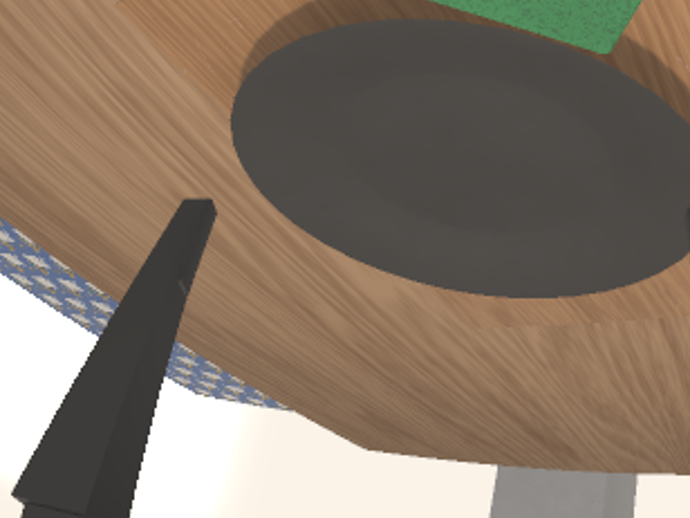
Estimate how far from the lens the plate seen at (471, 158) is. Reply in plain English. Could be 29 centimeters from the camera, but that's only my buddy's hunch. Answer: Depth: 38.8 centimeters.
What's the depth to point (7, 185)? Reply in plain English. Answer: It's 65 centimeters away.
